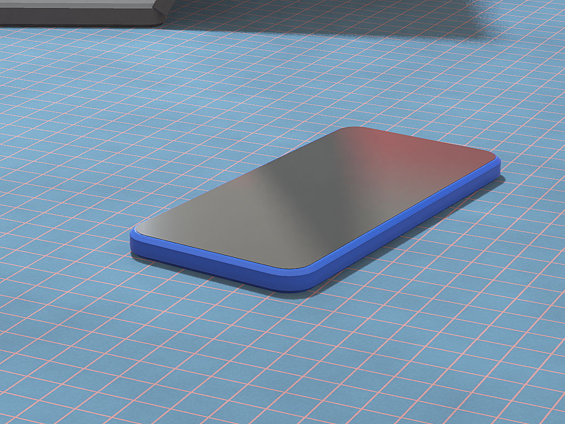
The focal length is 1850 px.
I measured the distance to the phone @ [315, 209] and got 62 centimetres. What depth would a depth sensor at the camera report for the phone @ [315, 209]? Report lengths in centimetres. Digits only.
62
